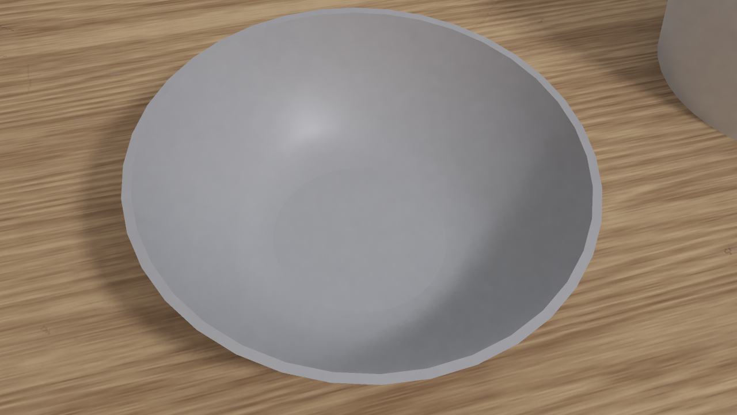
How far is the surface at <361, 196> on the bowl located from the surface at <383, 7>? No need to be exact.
12 centimeters
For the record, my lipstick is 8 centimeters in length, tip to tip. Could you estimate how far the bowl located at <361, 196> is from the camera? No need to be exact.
28 centimeters
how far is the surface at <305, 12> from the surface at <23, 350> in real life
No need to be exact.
15 centimeters
